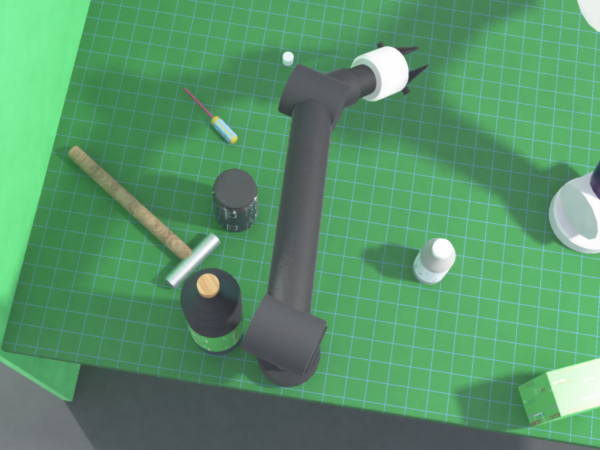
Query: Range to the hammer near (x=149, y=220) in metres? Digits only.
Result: 1.6
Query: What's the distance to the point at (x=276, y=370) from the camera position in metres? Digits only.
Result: 1.5
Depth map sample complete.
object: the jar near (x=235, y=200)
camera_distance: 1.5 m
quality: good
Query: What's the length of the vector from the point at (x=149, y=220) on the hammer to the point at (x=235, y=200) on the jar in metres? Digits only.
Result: 0.2
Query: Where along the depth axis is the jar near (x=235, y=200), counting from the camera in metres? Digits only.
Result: 1.5
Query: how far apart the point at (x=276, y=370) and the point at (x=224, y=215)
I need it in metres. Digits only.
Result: 0.3
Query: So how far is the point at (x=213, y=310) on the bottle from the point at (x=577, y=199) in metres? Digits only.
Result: 0.6
